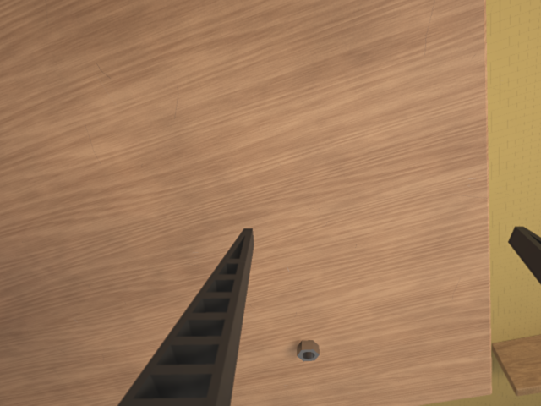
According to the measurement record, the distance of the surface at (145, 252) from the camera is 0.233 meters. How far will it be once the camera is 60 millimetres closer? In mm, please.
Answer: 173 millimetres
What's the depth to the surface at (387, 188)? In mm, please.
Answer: 189 millimetres
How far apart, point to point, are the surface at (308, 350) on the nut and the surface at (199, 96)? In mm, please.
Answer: 217 millimetres
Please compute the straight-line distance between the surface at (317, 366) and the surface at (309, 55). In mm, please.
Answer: 268 millimetres
